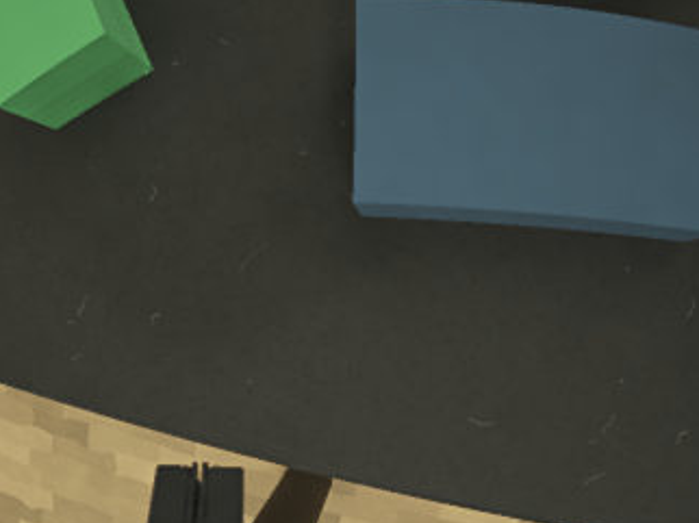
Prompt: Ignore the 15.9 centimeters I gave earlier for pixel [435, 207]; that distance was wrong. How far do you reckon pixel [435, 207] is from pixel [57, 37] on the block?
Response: Around 10.7 centimeters

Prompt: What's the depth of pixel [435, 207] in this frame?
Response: Around 13.2 centimeters

